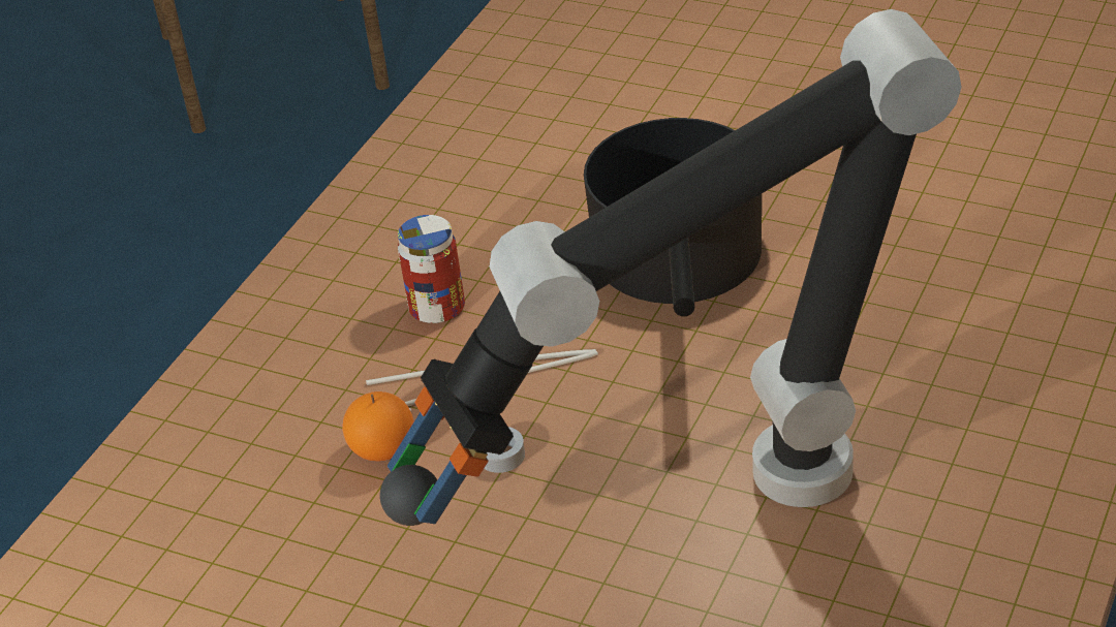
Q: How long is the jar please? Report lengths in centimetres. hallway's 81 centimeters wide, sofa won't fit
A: 12 centimeters
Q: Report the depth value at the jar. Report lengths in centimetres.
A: 212 centimeters
